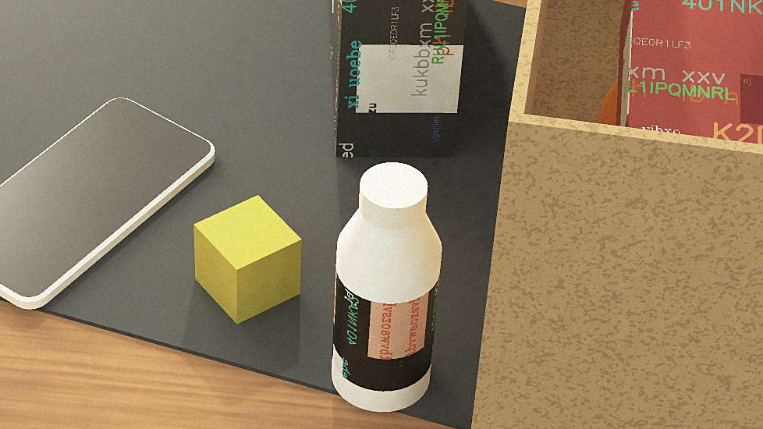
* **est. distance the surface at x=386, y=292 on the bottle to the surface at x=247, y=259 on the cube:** 100 millimetres
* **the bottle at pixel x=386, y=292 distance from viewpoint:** 924 millimetres
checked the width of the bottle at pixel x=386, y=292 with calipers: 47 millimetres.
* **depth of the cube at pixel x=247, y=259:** 996 millimetres
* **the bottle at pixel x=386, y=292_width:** 47 millimetres
